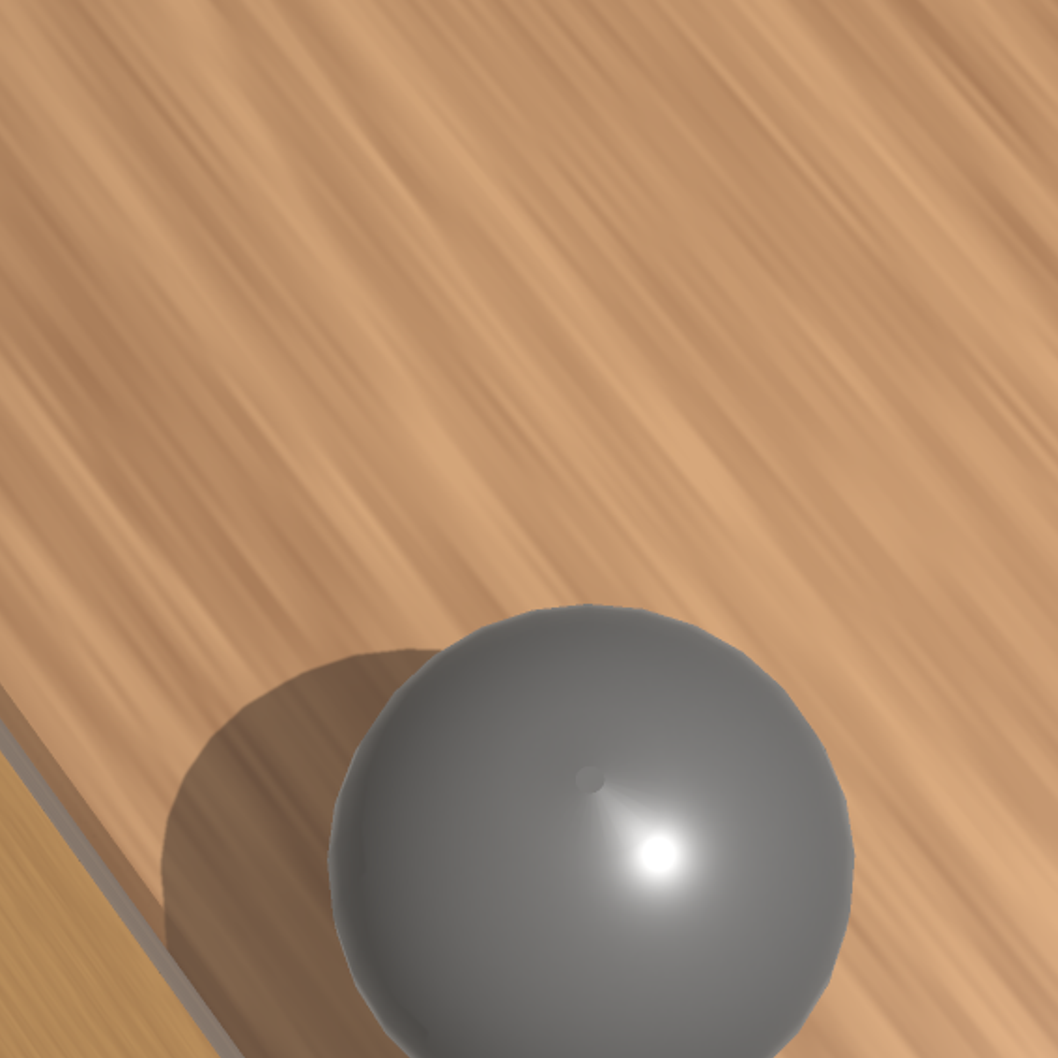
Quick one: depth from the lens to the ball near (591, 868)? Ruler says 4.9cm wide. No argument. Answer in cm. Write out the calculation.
True span = 4.9 cm (from the question)
Edge pixels: (405, 682), (777, 1053)
Span in the image = √((777 - 405)² + (1053 - 682)²) = 525 px
Focal length ≈ 3750 px
Distance = focal length · true span / span in the image = 3750 · 4.9 / 525 = 35.0 cm
